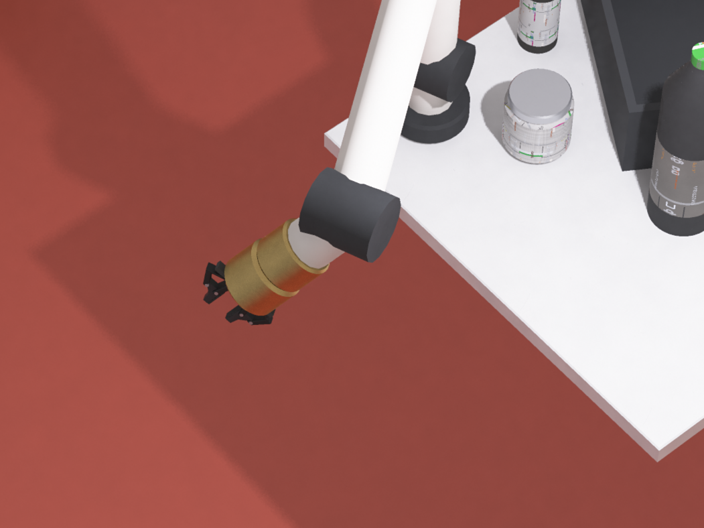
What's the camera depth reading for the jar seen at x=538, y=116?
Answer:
Somewhere near 4.17 m.
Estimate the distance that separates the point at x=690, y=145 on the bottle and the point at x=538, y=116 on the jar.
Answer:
Looks like 0.23 m.
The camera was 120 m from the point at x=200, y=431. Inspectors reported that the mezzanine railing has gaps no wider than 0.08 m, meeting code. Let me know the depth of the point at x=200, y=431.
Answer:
It looks closer to 5.01 m, so I'd double-check that 120 m.
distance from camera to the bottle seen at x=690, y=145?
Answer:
4.03 m.
